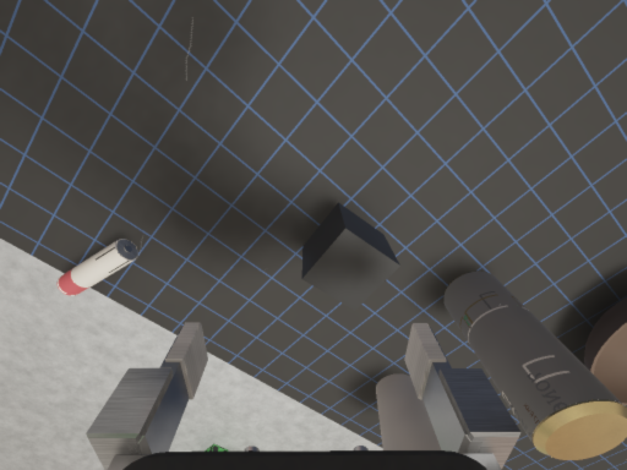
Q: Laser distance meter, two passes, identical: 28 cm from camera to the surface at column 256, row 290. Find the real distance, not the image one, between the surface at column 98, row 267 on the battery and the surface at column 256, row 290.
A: Approximately 13.1 cm
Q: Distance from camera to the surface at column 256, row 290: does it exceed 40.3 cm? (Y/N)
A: N
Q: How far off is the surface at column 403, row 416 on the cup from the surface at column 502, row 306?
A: Approximately 15 cm
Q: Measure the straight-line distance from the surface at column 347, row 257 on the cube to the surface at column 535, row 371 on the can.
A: Approximately 13.4 cm
